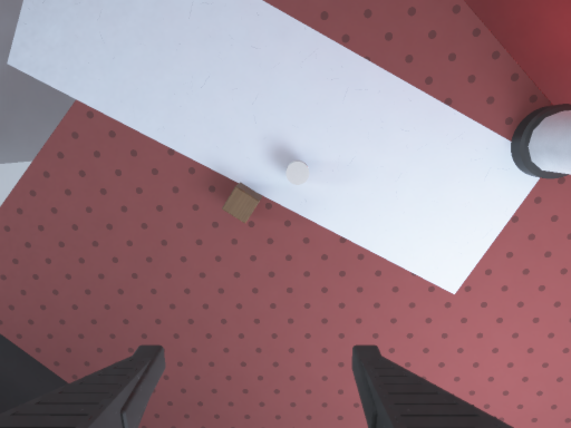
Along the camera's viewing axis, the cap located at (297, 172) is 39 cm out.
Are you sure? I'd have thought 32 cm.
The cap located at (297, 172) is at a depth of 39 cm.
